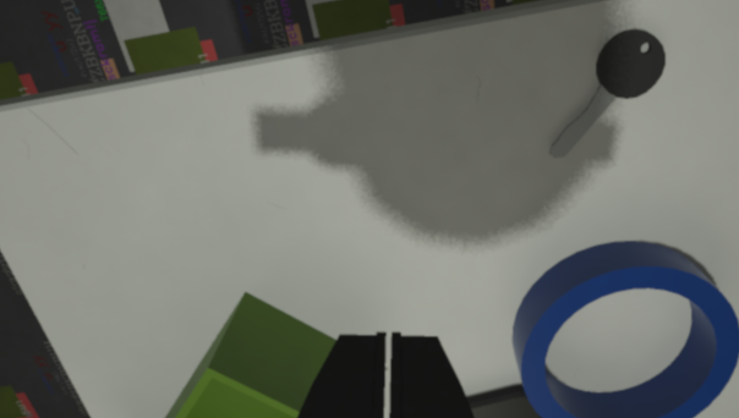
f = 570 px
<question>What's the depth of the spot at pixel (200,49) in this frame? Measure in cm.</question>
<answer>Close to 87.9 centimetres.</answer>
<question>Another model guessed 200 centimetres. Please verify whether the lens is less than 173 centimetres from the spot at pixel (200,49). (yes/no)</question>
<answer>yes</answer>
